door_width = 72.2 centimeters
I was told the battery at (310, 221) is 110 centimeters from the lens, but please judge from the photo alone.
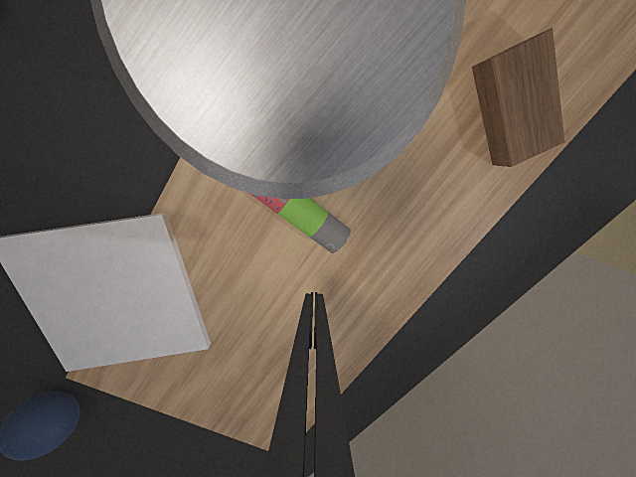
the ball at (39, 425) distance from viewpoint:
18.4 centimeters
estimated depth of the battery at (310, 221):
16 centimeters
